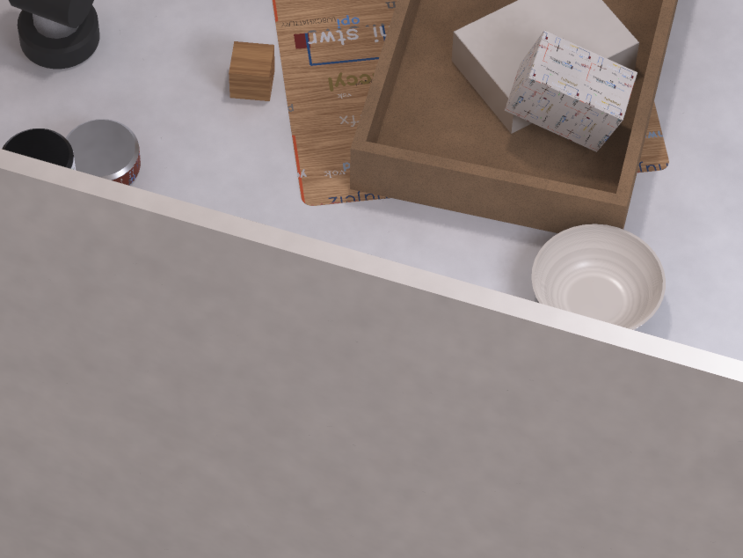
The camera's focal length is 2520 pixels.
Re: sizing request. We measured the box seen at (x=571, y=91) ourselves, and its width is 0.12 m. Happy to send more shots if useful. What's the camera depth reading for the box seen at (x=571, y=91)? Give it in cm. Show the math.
Real size = 12.0 cm (from the question)
Edges: (519, 67), (624, 115)
Size in pixels = sqrt((624 - 519)^2 + (115 - 67)^2) = 115 px
Distance from the camera = focal length * real size / size in pixels = 2520 * 12.0 / 115 = 263.0 cm
